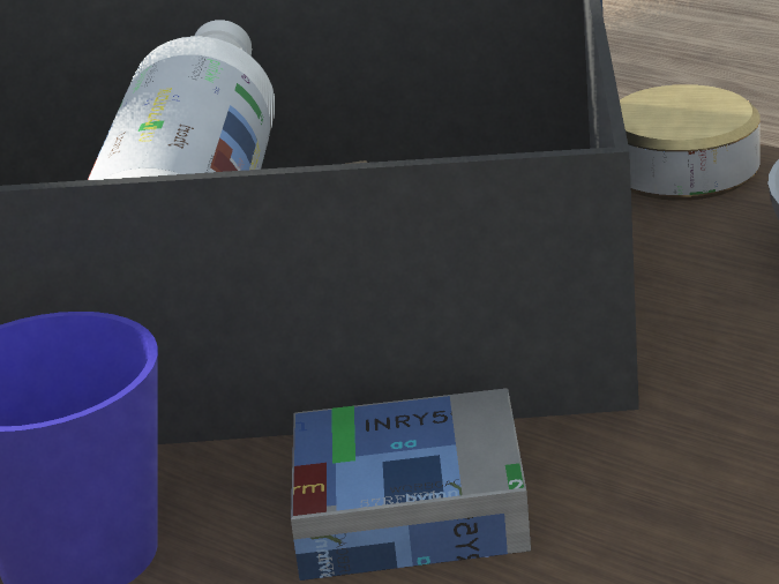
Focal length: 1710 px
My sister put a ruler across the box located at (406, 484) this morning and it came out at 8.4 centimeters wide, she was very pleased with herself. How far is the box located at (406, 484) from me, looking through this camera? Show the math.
Physical size ≈ 8.4 cm (your figure)
Edge pixels: (292, 497), (521, 468)
Size in pixels = √((521 − 292)² + (497 − 468)²) = 231 px
Depth = focal length × physical size ÷ size in pixels = 1710 × 8.4 ÷ 231 = 62.2 cm
